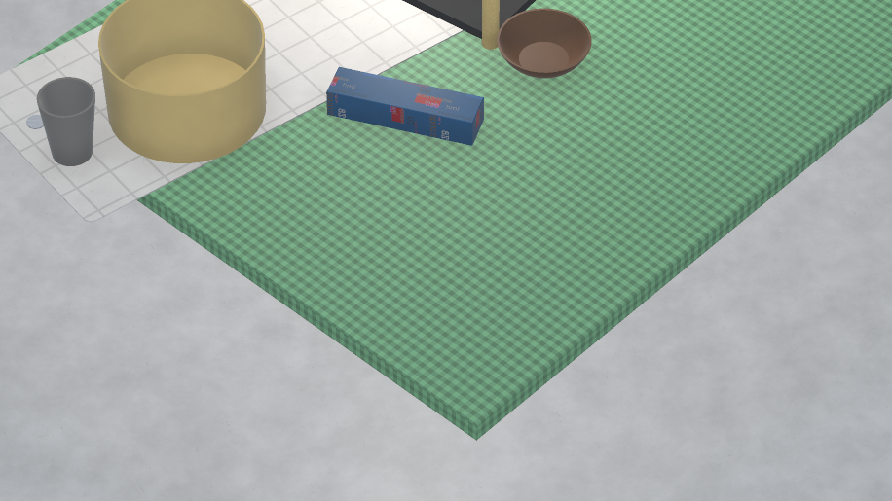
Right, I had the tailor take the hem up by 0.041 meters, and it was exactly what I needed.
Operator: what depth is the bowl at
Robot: about 4.3 meters
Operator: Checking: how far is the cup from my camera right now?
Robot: about 4 meters
